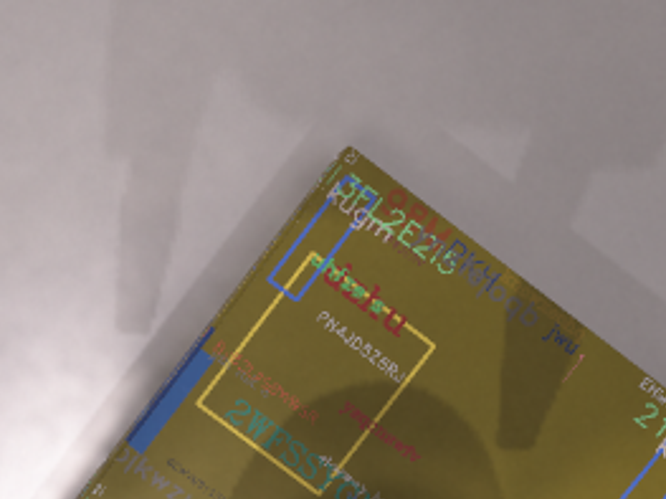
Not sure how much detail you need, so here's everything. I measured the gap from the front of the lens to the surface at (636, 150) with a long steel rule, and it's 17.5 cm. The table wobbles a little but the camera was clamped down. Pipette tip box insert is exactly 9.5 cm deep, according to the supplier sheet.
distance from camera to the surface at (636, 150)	17.5 cm.
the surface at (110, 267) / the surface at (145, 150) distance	2.7 cm.
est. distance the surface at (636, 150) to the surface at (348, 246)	7.2 cm.
